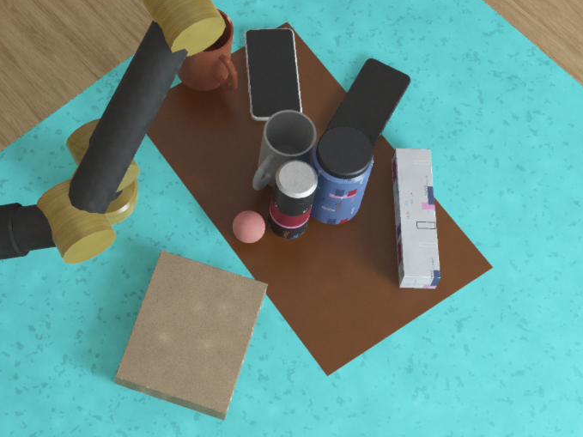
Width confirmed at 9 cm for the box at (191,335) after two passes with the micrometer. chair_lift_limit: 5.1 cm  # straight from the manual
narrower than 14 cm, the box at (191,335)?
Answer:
yes
